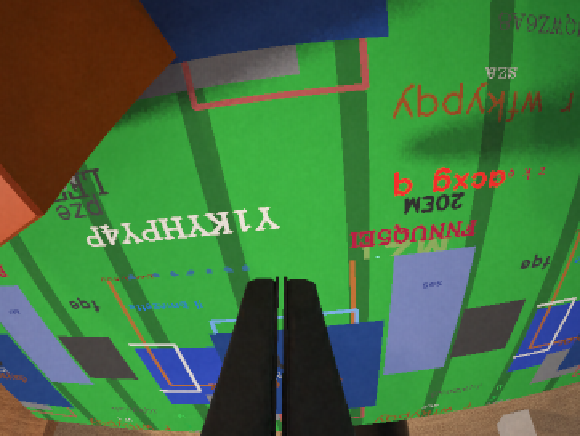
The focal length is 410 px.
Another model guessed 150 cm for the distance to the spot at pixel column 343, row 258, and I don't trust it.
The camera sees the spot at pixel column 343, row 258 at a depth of 15.1 cm.
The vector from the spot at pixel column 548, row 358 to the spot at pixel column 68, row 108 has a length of 26.2 cm.
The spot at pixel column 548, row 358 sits 20.3 cm from the camera.
